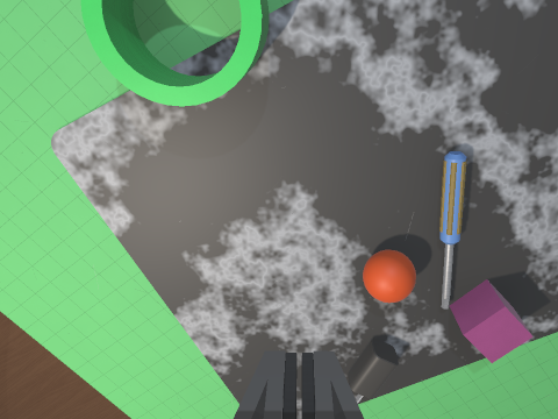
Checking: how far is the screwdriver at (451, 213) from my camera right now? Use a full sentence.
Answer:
The screwdriver at (451, 213) has a depth from the camera of 32.4 cm.
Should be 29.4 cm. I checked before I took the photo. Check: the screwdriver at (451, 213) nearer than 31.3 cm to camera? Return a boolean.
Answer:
true
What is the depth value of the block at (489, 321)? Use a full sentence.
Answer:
The camera depth at the block at (489, 321) is 30.2 cm.
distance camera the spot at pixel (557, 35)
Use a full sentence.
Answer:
The spot at pixel (557, 35) has a depth from the camera of 26.1 cm.
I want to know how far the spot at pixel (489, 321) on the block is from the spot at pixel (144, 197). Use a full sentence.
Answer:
Measured point to point, the spot at pixel (489, 321) on the block and the spot at pixel (144, 197) are 24.9 cm apart.
